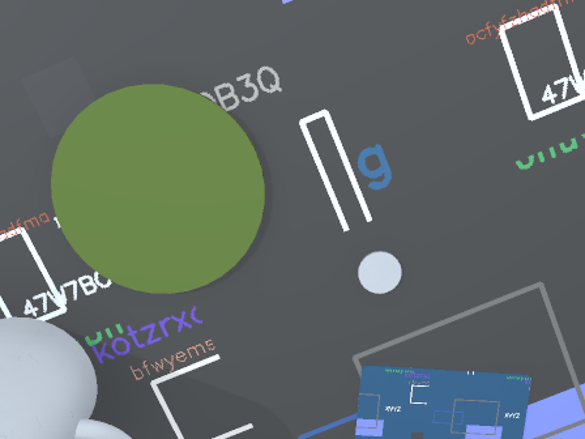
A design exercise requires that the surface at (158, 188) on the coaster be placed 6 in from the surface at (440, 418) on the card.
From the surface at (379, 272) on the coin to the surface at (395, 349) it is 1.6 in.
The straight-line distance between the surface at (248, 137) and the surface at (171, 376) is 4.9 in.
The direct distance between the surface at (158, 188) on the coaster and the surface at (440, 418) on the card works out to 7.1 in.
